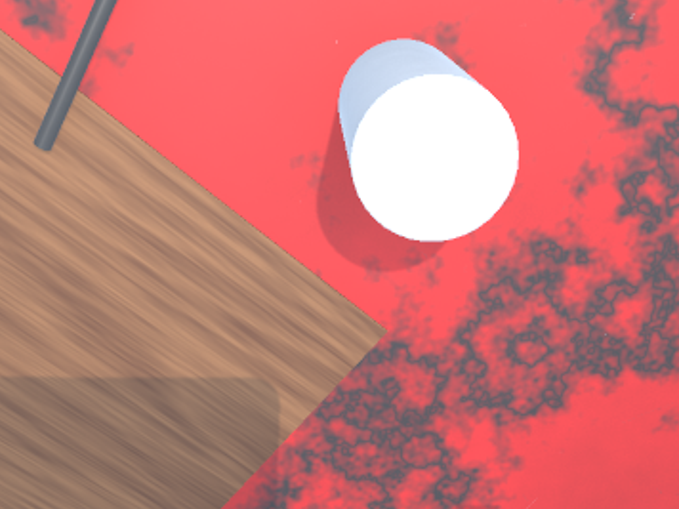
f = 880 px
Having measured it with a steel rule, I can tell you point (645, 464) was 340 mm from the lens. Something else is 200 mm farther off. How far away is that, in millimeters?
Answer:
540
